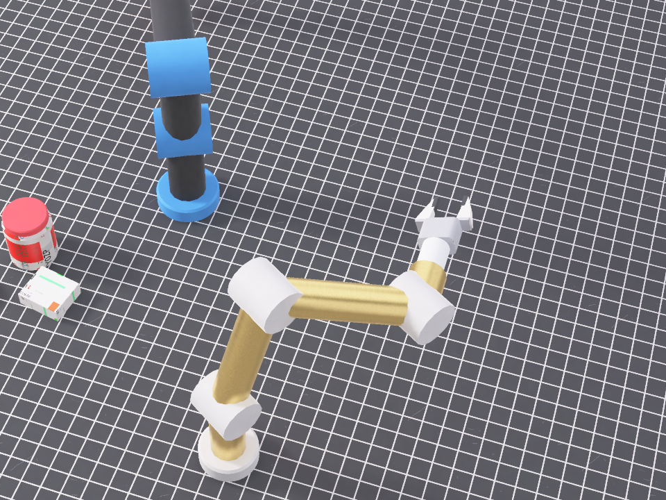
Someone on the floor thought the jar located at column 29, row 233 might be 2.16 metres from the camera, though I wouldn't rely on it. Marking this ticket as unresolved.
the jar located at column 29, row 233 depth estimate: 2.13 metres.
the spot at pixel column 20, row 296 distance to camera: 2.15 metres.
